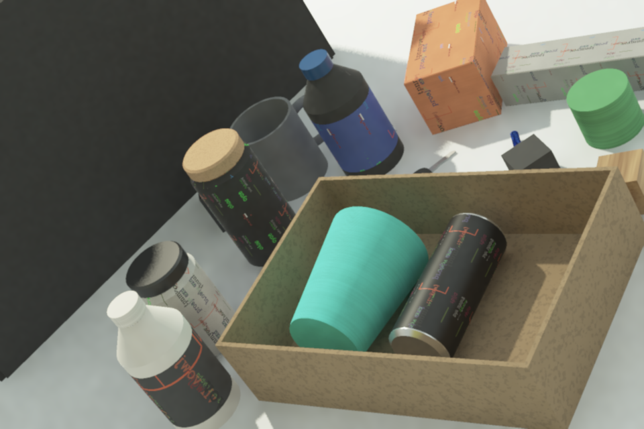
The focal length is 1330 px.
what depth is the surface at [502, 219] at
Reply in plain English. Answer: Measured from the camera, the surface at [502, 219] is 44.9 inches away.
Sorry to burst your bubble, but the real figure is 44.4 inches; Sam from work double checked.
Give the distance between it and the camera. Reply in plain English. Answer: In camera coordinates, the surface at [502, 219] has a depth of 44.4 inches.
